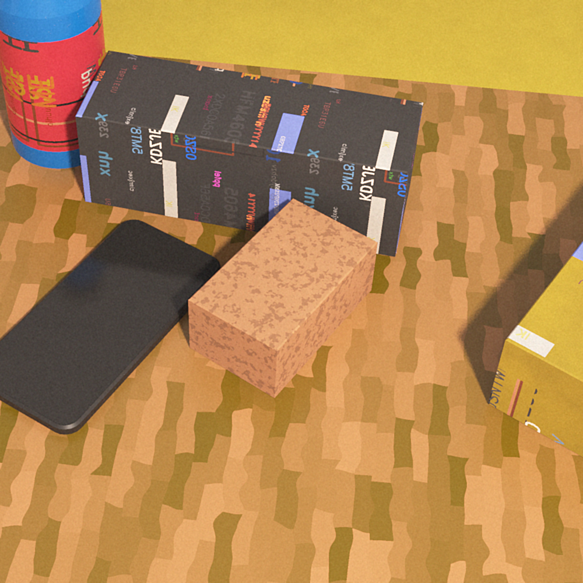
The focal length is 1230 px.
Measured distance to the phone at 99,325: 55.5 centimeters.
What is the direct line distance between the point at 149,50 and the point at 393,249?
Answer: Around 120.8 centimeters
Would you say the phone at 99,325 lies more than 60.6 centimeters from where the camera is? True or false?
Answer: False
